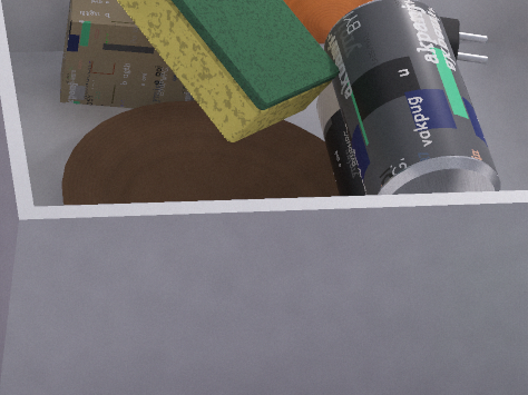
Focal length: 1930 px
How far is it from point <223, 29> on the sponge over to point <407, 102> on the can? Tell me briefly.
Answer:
My estimate is 10 cm.
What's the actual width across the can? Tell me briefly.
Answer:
6 cm, roughly.
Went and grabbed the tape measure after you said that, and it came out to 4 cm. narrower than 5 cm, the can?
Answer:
Yep.
